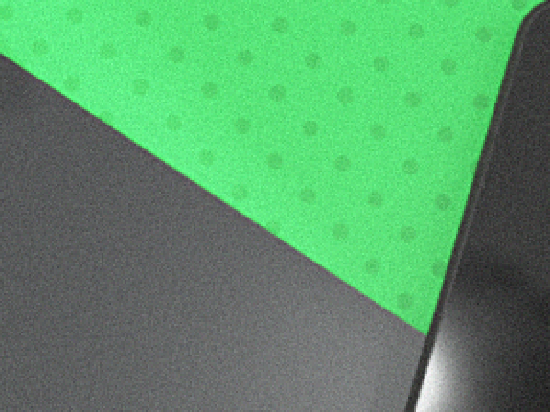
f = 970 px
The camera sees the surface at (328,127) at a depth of 8.9 inches.
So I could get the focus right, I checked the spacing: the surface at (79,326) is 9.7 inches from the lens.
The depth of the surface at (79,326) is 9.7 inches.
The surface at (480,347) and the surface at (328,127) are 2.5 inches apart.
